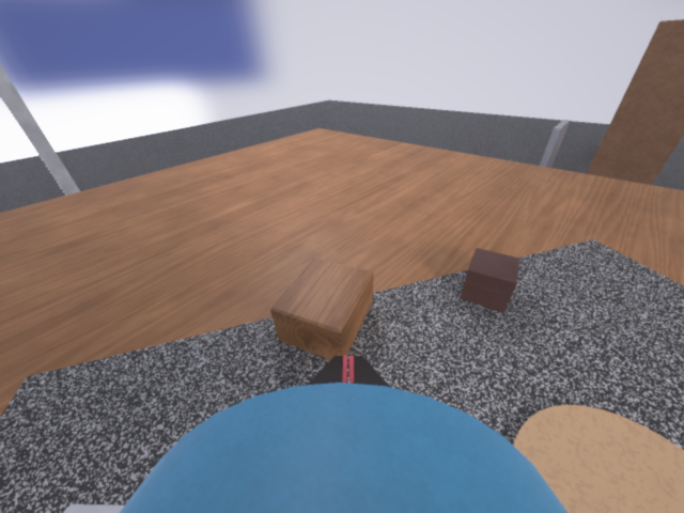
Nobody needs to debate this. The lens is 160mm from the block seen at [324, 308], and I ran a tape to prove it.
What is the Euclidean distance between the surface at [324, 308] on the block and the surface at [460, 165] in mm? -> 376mm
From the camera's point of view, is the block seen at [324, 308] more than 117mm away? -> yep
